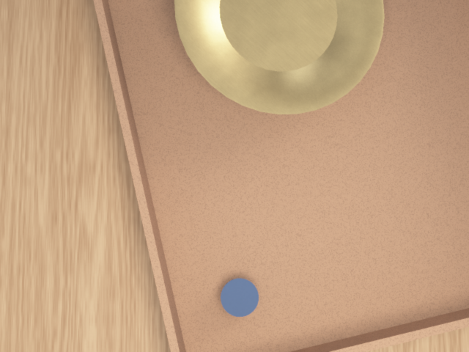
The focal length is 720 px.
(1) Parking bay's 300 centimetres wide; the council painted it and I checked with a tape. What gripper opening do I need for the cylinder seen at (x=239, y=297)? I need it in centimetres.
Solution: 3.7 centimetres
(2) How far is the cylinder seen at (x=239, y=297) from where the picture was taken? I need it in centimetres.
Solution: 71.9 centimetres
